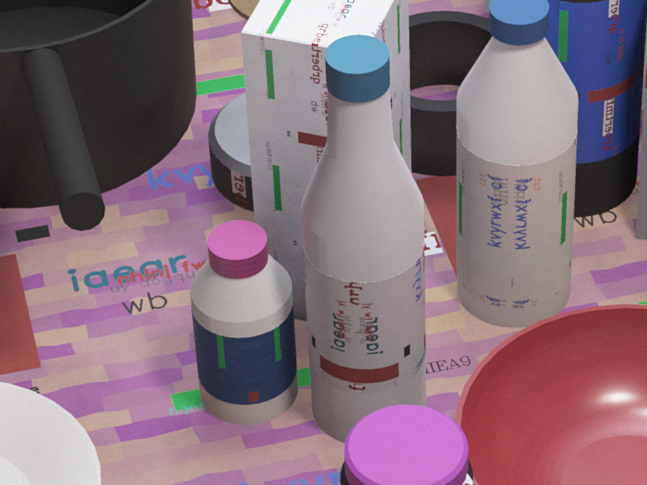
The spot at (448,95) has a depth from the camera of 150 cm.
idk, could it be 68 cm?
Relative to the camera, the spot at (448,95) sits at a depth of 150 cm.
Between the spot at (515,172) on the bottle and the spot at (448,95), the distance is 23 cm.
